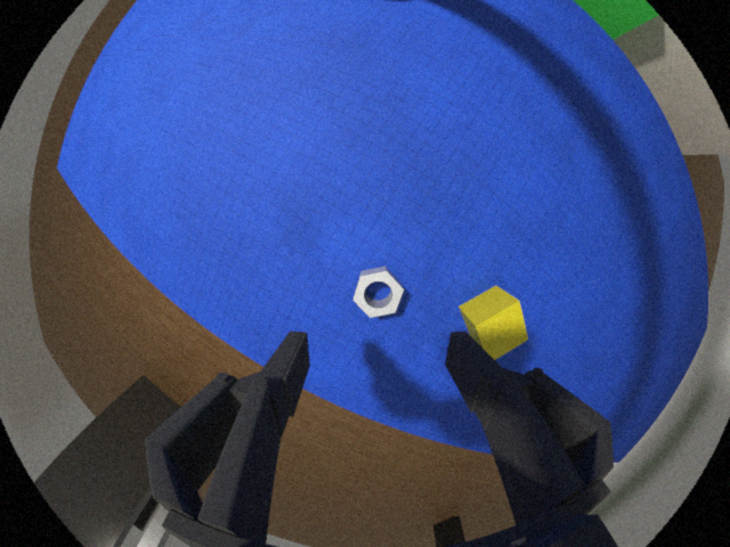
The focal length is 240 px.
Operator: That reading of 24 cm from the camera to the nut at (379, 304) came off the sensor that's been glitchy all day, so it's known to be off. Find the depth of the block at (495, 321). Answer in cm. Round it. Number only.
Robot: 15
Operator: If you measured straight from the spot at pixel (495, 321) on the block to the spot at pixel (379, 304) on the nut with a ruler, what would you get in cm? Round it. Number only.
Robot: 9
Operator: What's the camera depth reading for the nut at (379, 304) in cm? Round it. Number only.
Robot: 18
